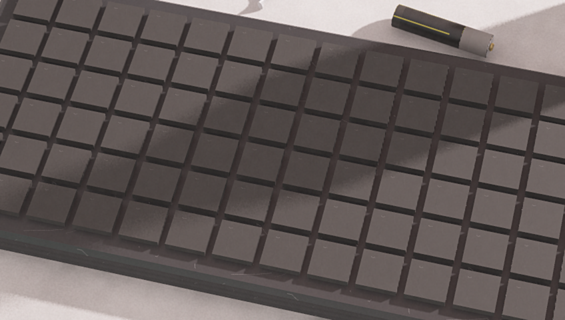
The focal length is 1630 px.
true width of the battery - 10 mm
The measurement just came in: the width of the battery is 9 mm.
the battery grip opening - 9 mm
